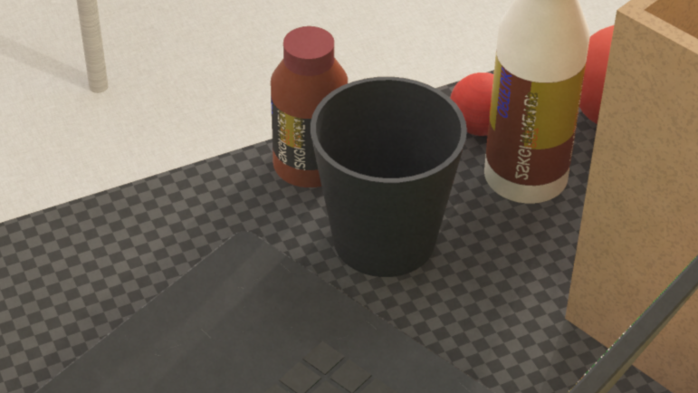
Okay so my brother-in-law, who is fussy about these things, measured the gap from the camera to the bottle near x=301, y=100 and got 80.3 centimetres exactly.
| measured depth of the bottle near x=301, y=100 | 80.3 centimetres |
